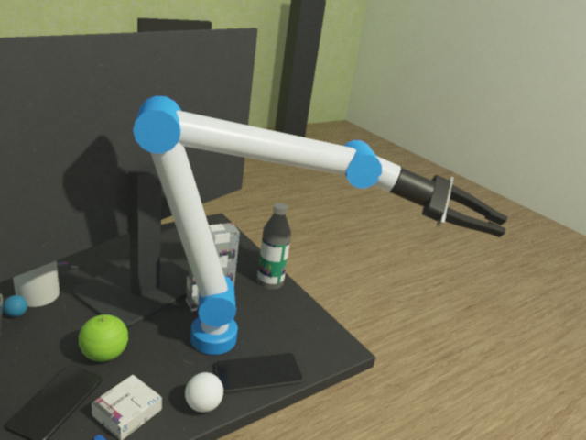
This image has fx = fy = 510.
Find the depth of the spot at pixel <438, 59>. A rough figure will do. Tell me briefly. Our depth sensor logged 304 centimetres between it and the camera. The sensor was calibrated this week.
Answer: According to the information above, 304 centimetres.
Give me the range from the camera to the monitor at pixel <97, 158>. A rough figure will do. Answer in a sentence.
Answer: It's 70 centimetres away.
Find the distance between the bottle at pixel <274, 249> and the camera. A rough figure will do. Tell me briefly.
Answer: 88 centimetres.
